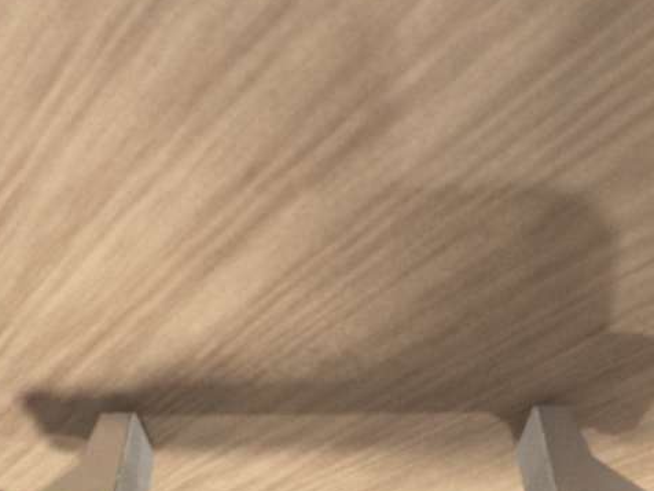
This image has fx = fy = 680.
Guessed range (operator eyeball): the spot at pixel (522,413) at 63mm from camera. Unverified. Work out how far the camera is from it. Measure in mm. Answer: 130 mm
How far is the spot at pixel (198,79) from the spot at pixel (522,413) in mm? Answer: 90 mm
